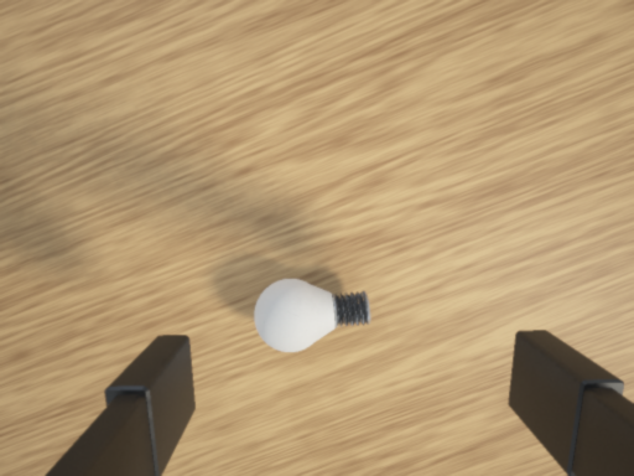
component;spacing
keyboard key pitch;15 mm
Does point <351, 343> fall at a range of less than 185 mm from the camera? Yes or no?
yes
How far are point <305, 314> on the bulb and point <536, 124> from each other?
approximately 121 mm
